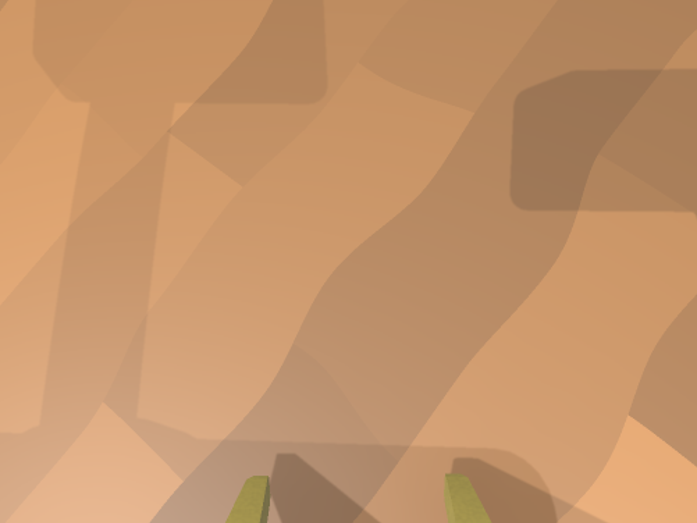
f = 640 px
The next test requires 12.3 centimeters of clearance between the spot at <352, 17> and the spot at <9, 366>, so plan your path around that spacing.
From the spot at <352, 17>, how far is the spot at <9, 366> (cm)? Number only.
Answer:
10.5
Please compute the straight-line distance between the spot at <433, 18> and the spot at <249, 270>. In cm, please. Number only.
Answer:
6.9
